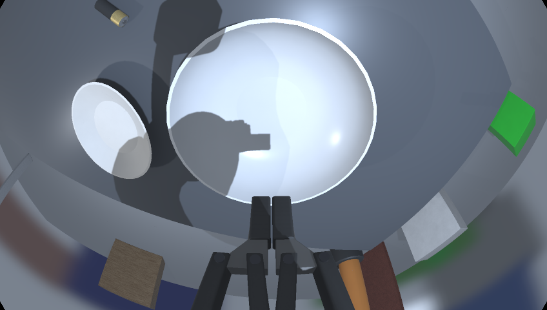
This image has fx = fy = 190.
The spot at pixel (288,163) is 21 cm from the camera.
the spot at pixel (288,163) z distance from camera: 21 cm
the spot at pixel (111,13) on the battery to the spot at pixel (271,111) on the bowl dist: 19 cm
